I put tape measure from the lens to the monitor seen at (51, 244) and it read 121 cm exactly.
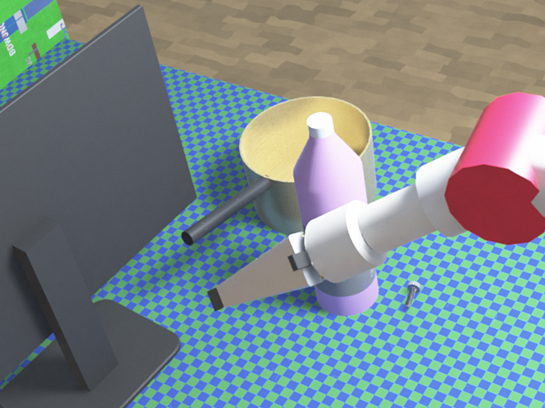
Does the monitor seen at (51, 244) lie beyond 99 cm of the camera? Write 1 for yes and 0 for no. 1
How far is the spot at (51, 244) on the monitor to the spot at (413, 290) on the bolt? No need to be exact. About 50 cm
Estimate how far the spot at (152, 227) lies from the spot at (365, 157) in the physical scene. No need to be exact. About 33 cm
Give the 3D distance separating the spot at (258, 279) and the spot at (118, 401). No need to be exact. About 51 cm
